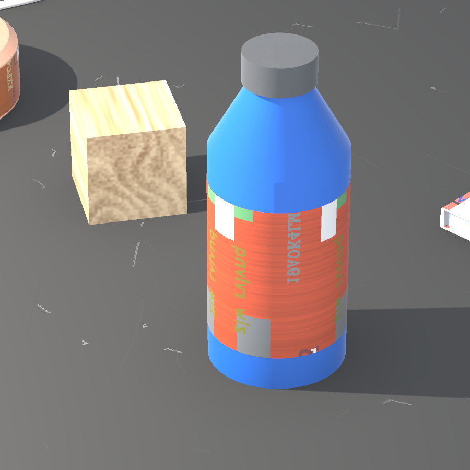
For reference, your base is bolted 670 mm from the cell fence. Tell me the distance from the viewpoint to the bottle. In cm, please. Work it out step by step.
Physical span ~ 5.7 cm
Opposite edges: (207, 210), (349, 210)
Span in pixels = 349 - 207 = 142 px
Focal length ~ 2700 px
Depth = focal length * physical span / span in pixels = 2700 * 5.7 / 142 = 108.4 cm
